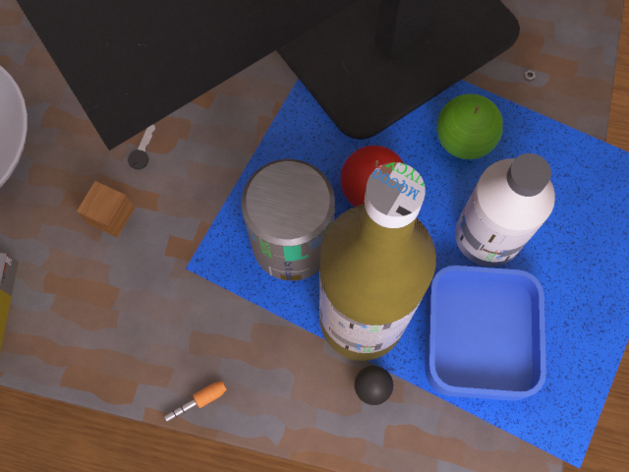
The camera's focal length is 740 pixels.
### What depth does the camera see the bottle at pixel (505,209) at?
57.2 centimetres

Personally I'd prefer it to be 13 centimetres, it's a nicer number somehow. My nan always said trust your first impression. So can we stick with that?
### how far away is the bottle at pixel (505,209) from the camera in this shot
57.2 centimetres

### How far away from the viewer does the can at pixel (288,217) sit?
57.5 centimetres

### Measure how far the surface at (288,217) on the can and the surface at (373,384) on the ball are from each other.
15.8 centimetres

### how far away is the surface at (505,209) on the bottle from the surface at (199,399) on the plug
29.8 centimetres

